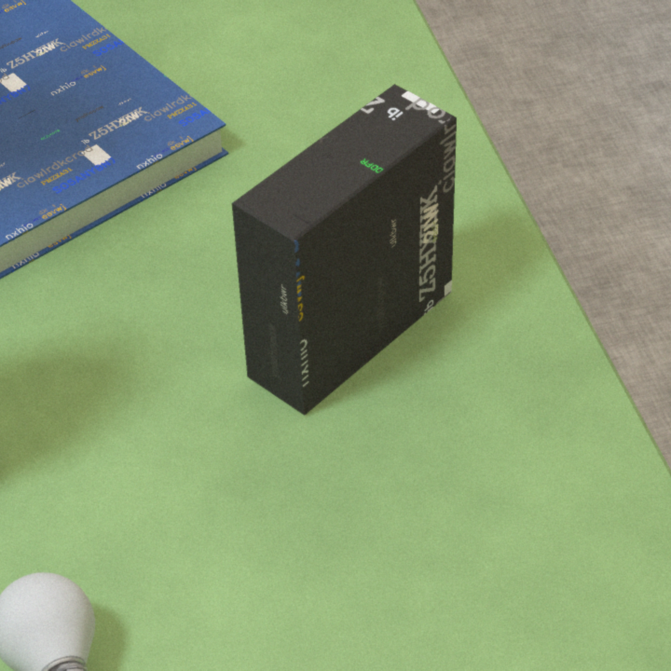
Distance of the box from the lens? 56 cm
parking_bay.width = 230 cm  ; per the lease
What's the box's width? 9 cm
